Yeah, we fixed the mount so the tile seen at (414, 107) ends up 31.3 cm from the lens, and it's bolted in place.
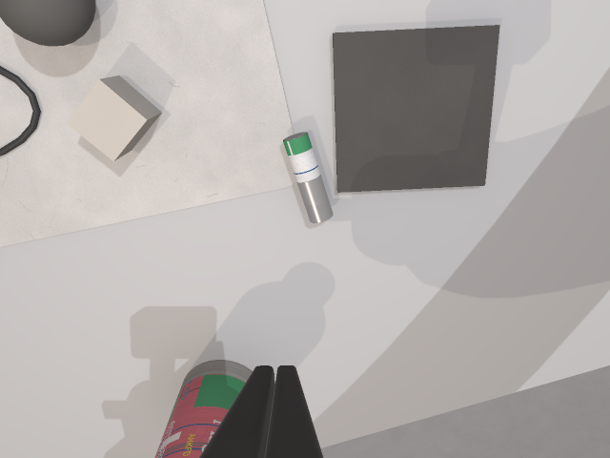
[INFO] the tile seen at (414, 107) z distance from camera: 31.3 cm
